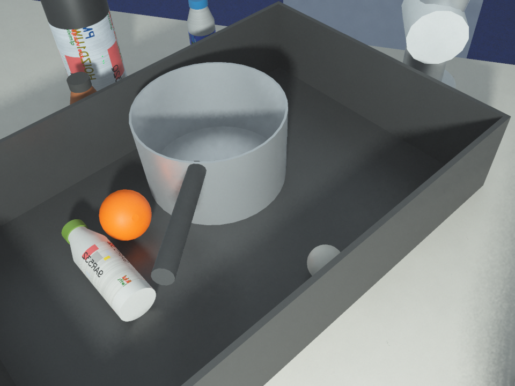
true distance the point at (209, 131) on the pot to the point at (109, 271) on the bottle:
29.6 cm.
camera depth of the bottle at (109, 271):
58.7 cm.
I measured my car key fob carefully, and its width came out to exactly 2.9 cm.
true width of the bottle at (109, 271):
4.5 cm.
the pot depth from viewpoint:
80.3 cm.
